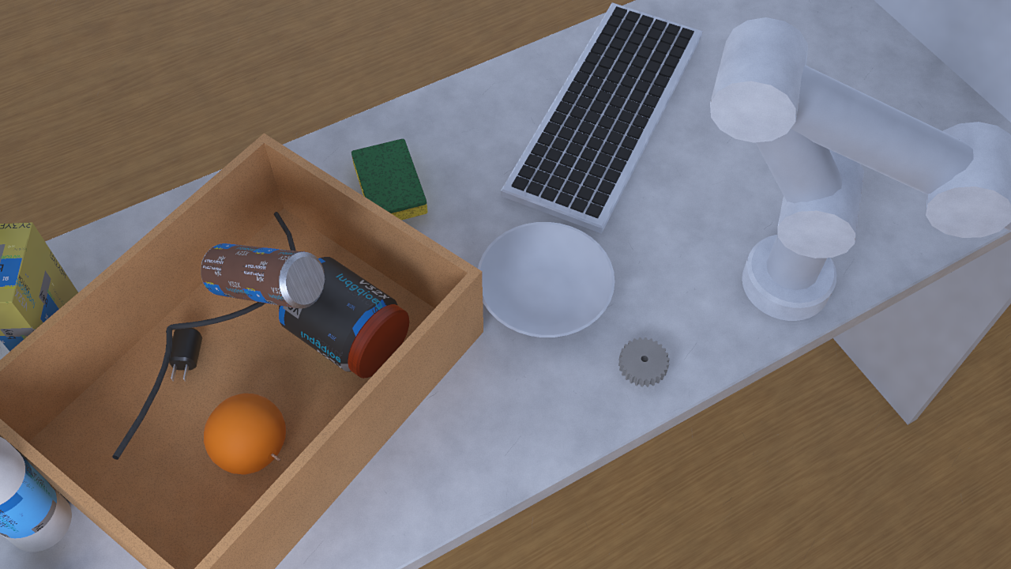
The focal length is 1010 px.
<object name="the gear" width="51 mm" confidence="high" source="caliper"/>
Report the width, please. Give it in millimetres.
51 mm
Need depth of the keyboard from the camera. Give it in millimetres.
1241 mm
